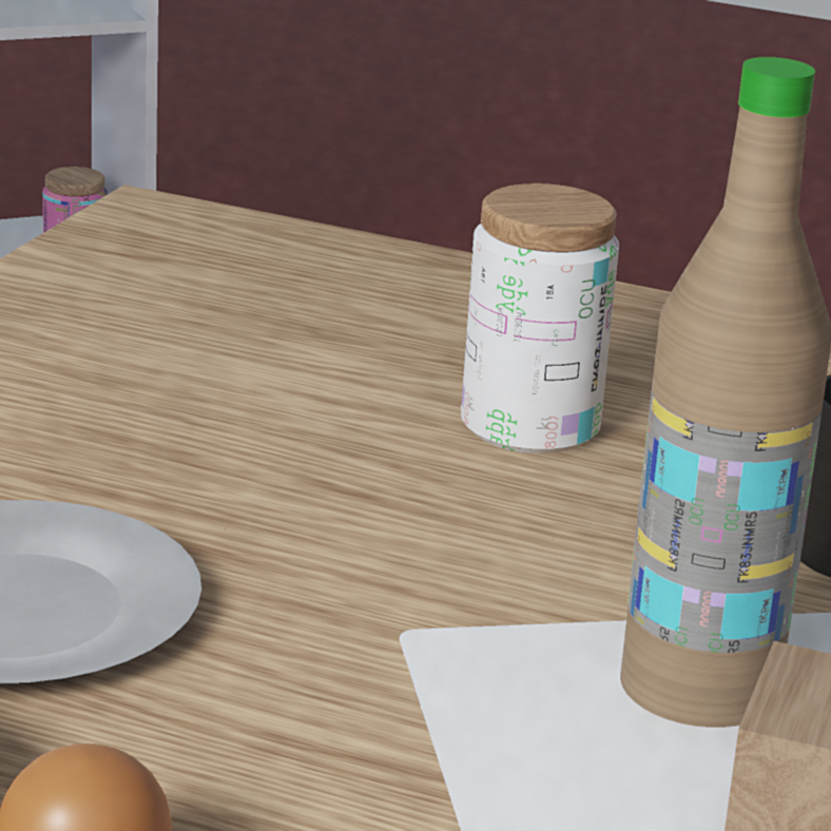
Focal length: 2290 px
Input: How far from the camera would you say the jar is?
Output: It's about 1258 mm away.
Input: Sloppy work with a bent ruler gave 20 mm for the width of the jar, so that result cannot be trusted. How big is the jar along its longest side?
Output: It comes to about 152 mm.
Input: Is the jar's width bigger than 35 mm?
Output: yes
